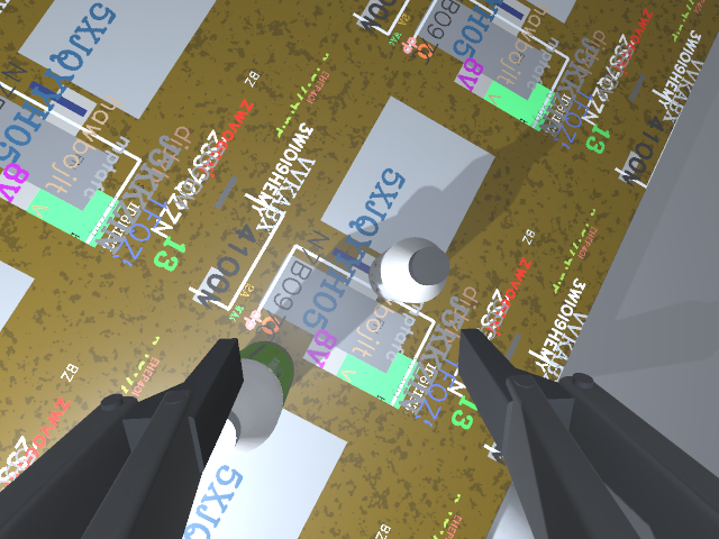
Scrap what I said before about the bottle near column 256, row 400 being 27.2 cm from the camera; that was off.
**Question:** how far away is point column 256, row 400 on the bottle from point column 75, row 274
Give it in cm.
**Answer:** approximately 29.1 cm

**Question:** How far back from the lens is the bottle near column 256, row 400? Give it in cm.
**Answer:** approximately 26.1 cm

